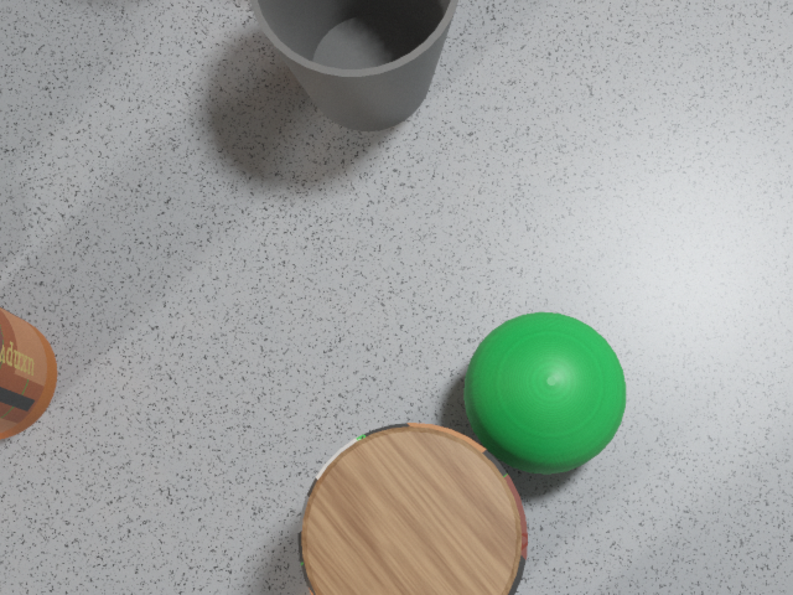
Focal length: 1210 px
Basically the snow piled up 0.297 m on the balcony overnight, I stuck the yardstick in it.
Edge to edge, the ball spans 0.064 m.
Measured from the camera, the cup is 0.567 m away.
